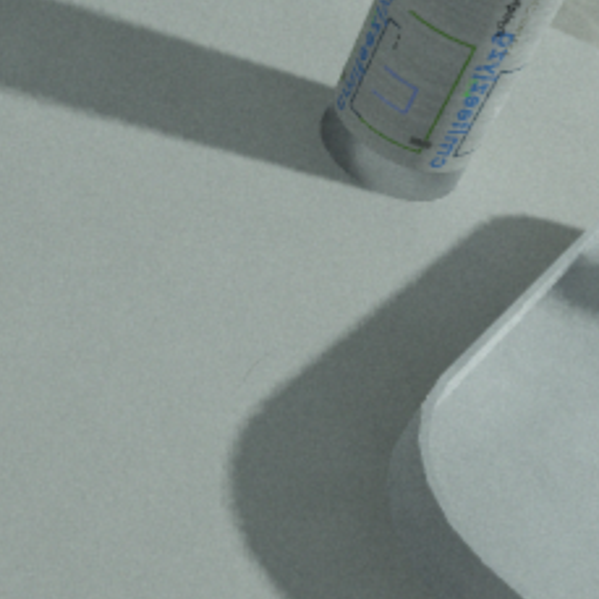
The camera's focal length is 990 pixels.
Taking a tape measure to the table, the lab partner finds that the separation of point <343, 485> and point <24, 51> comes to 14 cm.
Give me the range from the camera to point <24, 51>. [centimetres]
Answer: 25.6 cm
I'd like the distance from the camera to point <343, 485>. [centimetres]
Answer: 20 cm
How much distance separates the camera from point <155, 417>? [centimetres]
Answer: 19.6 cm
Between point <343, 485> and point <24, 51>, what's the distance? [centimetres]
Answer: 14 cm
